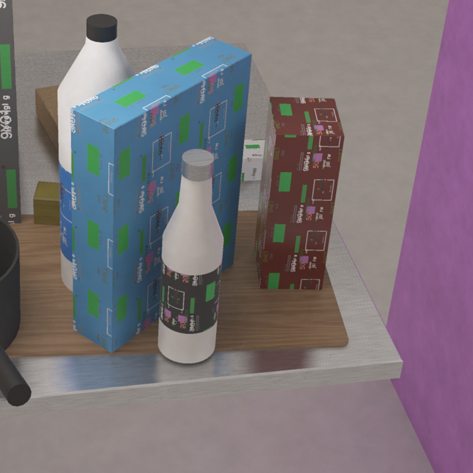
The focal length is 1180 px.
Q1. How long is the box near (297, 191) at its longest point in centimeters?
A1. 21.5

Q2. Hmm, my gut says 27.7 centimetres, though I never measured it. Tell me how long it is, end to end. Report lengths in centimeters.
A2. 21.5

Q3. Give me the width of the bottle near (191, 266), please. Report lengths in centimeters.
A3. 5.9

